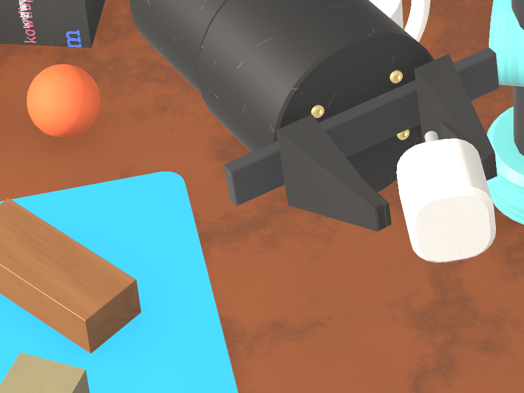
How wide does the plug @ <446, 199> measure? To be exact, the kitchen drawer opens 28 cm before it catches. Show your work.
Distance ≈ 98.1 cm
Edges: (402, 205), (487, 185)
Apparent size = √((487 − 402)² + (205 − 185)²) = 87 px
Focal length ≈ 2790 px
Physical size = distance × apparent size ÷ focal length = 98.1 × 87 ÷ 2790 = 3.1 cm
